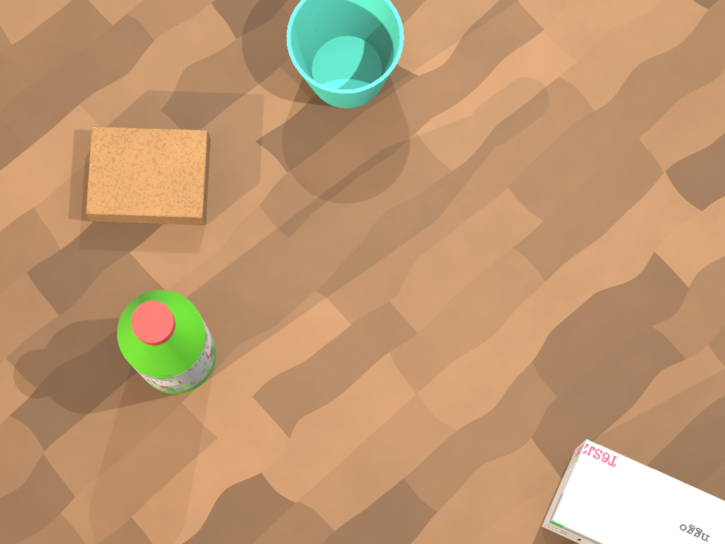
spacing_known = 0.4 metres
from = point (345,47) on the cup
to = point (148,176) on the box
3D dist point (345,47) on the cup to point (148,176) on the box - 0.4 metres
